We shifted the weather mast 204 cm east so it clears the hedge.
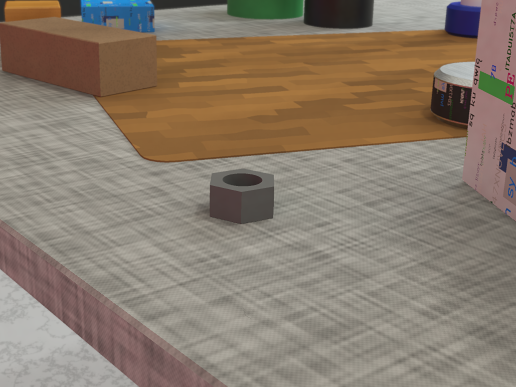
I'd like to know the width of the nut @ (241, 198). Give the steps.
Distance from the camera ≈ 41.5 cm
Edge pixels: (209, 196), (273, 196)
Size in the image = 273 - 209 = 64 px
Focal length ≈ 840 px
True size = distance from the camera * size in the image / focal length = 41.5 * 64 / 840 = 3.2 cm
